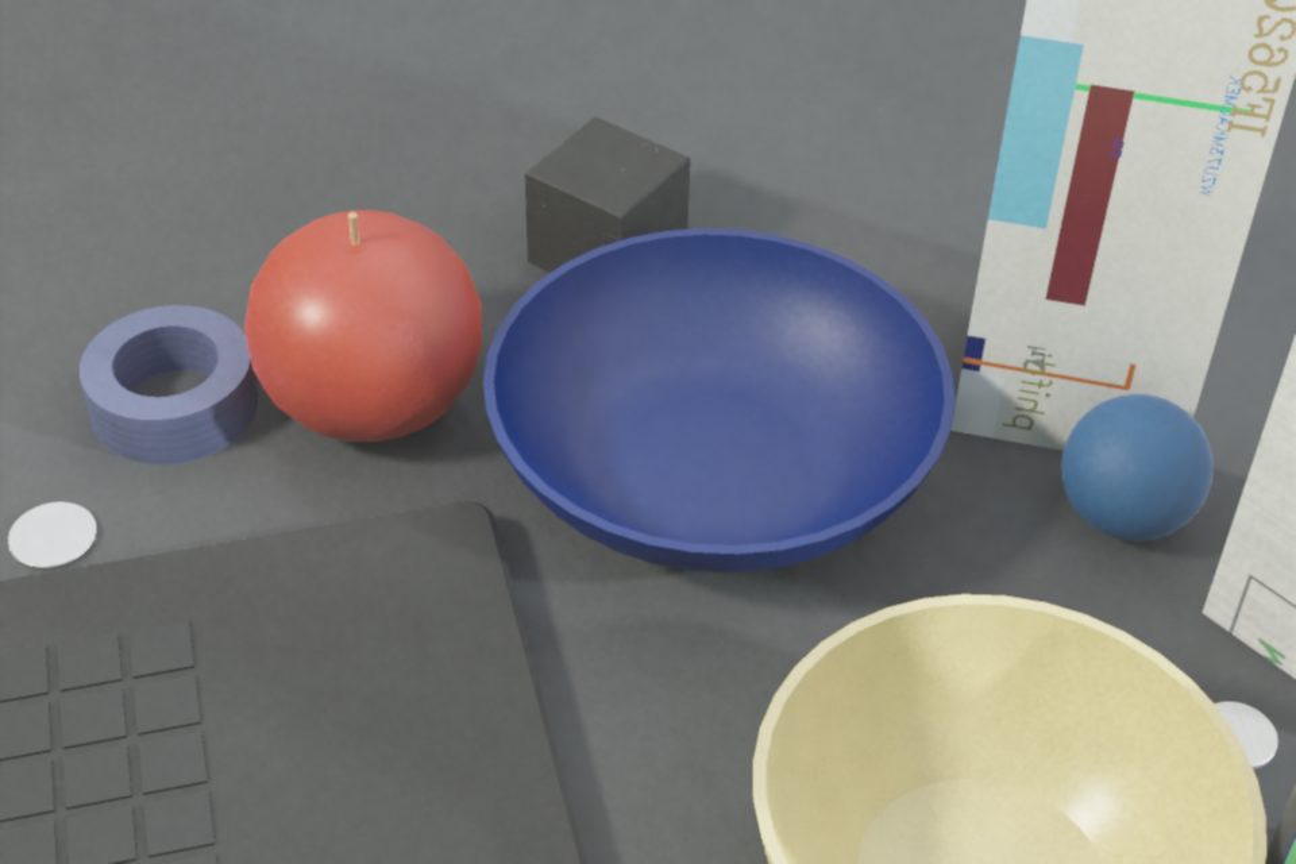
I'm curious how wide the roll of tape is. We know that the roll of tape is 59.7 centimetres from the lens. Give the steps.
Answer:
Distance ~ 59.7 cm (given)
Opposite edges: (87, 405), (252, 364)
Size in pixels = sqrt((252 - 87)**2 + (405 - 364)**2) = 170 px
Focal length ~ 1980 px
Actual size = distance * size in pixels / focal length = 59.7 * 170 / 1980 = 5.1 cm
